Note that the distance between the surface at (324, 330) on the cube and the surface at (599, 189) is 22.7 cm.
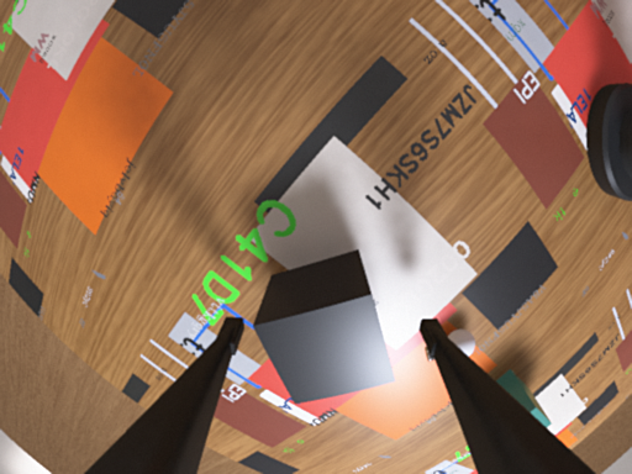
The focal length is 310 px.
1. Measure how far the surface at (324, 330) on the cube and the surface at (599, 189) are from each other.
22.7 cm
